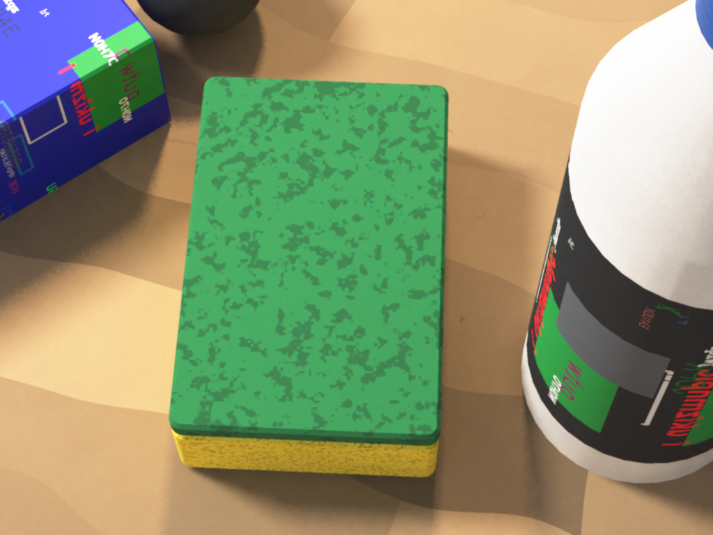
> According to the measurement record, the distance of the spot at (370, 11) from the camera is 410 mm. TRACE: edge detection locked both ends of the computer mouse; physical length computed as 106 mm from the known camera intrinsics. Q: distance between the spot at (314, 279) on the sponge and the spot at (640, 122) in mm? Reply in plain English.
I get 111 mm.
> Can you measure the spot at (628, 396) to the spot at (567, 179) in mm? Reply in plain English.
It comes to 52 mm.
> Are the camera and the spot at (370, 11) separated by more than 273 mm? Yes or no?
Yes.
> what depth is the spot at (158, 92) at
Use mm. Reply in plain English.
381 mm.
